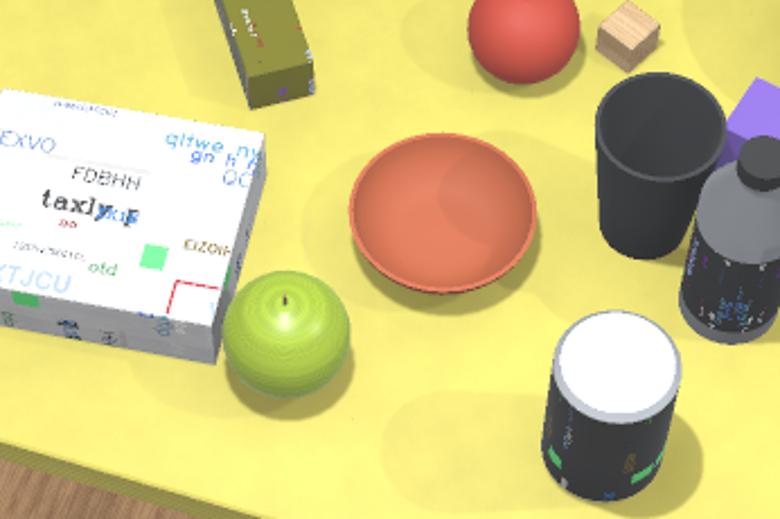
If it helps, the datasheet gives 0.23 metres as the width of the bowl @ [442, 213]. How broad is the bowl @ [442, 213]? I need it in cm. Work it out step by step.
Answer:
Physical span = 23.0 cm (given)
There's nothing to calculate: the width is 23.0 cm.
